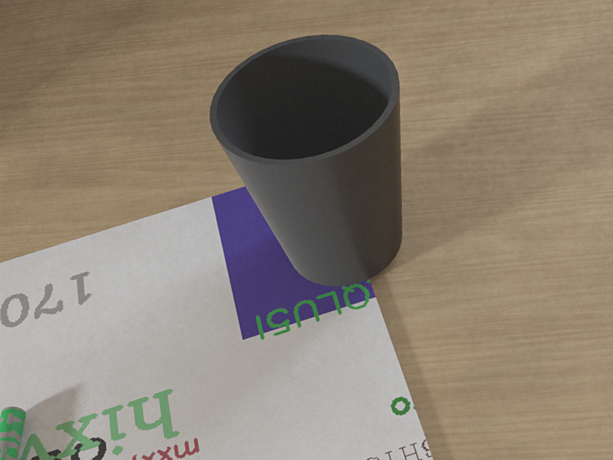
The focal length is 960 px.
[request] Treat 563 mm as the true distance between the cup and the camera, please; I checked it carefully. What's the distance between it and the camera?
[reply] 563 mm.
